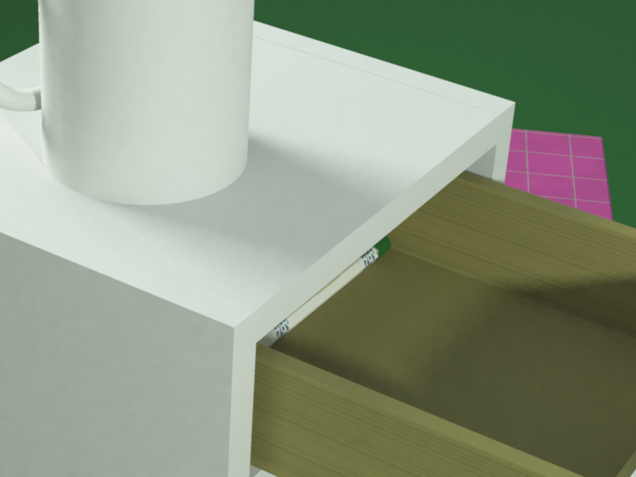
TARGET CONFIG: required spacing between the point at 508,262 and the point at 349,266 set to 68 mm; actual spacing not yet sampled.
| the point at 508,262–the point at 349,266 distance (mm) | 77 |
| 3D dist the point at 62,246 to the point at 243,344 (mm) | 88 |
